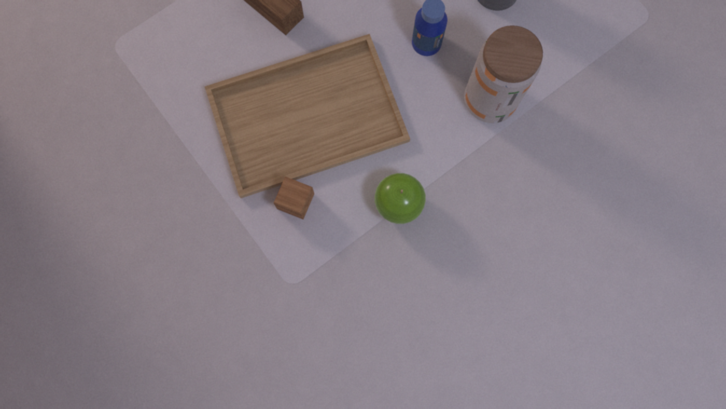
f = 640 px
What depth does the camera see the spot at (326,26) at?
about 36.9 inches
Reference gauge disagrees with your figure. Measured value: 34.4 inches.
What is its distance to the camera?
34.4 inches
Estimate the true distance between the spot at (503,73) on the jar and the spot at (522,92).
about 2.1 inches
